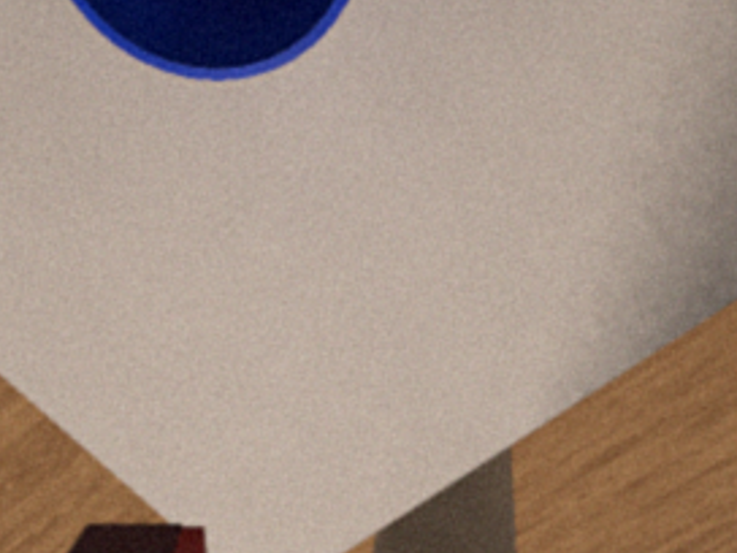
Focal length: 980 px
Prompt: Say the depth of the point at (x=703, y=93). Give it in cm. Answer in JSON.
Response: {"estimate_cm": 34}

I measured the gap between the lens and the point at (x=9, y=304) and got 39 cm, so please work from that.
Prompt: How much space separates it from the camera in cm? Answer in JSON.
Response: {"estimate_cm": 39}

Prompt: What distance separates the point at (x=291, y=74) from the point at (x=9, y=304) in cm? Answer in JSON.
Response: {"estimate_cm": 15}

